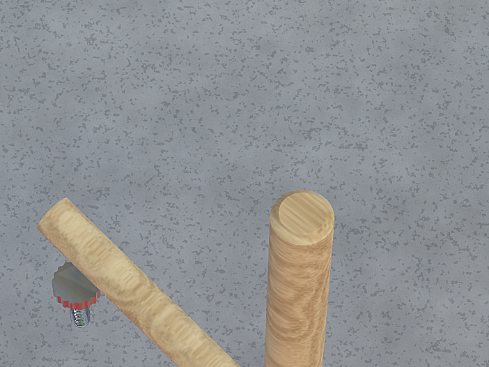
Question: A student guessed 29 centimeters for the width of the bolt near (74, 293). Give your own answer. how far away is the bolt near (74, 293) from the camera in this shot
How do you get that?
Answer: Physical span ≈ 1.4 cm
Opposite edges: (53, 275), (89, 310)
Apparent span = √((89 − 53)² + (310 − 275)²) = 50 px
Focal length ≈ 2450 px
Distance = focal length × physical span ÷ apparent span = 2450 × 1.4 ÷ 50 = 68.6 cm
